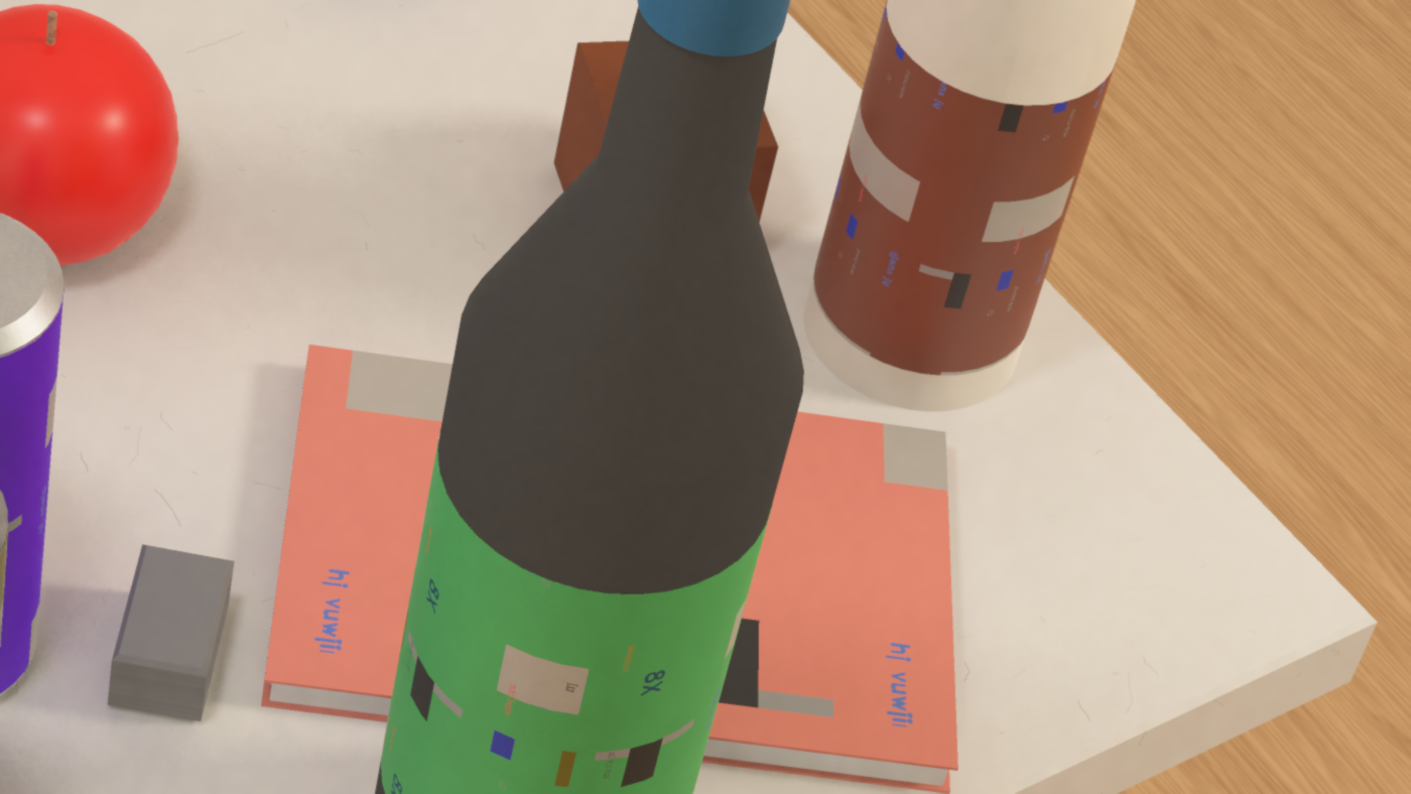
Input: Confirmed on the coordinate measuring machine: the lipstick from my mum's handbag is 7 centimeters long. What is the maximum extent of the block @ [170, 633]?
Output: 4.3 centimeters
